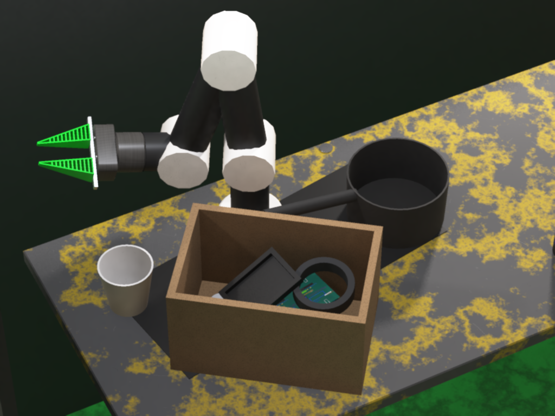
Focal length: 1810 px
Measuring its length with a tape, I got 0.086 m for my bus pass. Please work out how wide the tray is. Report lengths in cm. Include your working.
Distance ~ 280.7 cm
Endpoints: (243, 301), (288, 263)
Span in pixels = sqrt((288 - 243)**2 + (301 - 263)**2) = 59 px
Physical span = distance * span in pixels / focal length = 280.7 * 59 / 1810 = 9.1 cm
